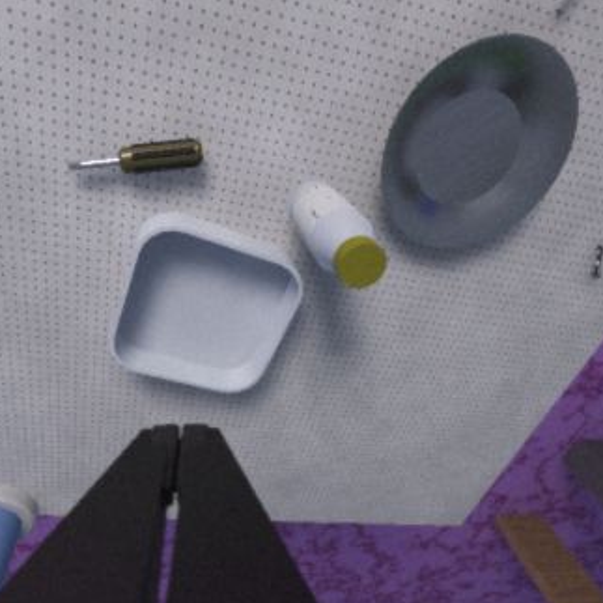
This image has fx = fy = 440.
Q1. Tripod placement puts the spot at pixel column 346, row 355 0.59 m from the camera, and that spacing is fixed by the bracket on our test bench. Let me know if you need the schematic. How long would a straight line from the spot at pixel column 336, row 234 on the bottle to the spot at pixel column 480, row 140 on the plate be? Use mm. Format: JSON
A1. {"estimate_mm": 219}

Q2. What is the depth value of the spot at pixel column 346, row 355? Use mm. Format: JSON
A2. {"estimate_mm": 590}

